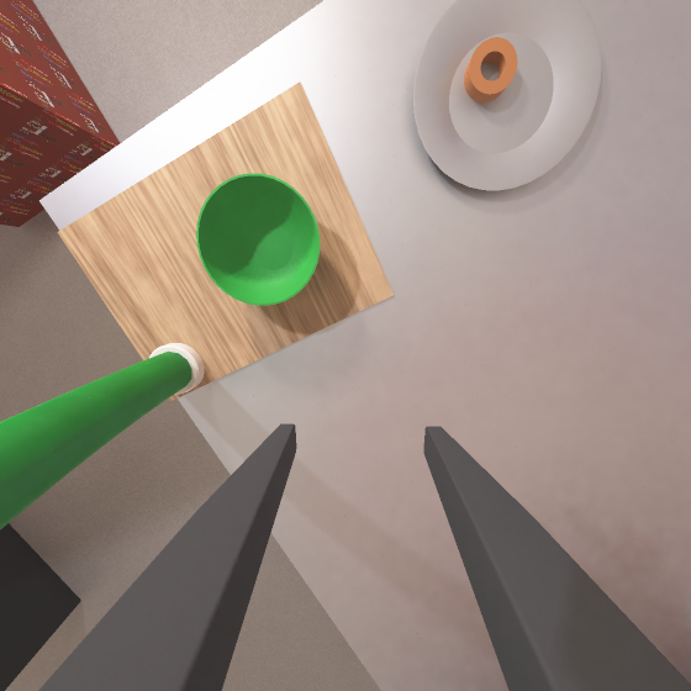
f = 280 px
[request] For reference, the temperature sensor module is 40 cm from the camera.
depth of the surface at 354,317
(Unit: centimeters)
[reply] 46.7
